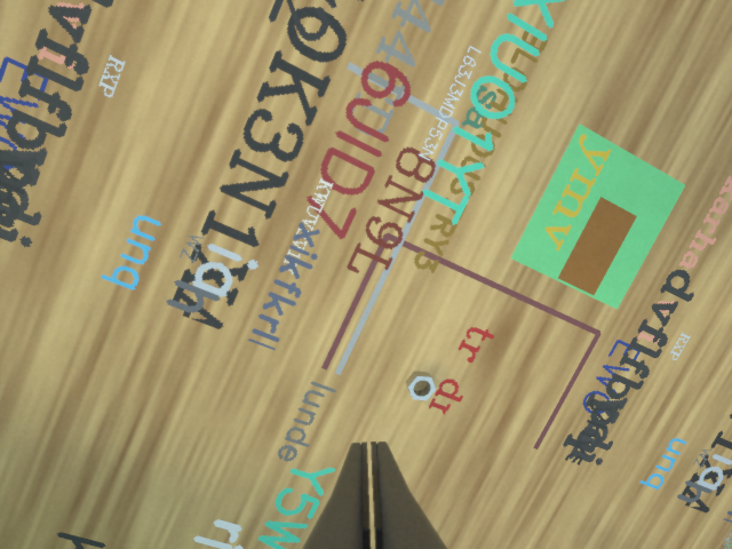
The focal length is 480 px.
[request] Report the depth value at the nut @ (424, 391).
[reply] 186 millimetres
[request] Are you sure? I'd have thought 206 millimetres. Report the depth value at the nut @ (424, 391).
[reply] 186 millimetres
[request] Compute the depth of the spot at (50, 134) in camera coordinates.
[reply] 150 millimetres
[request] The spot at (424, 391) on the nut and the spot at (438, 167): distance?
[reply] 85 millimetres
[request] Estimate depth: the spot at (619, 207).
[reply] 185 millimetres
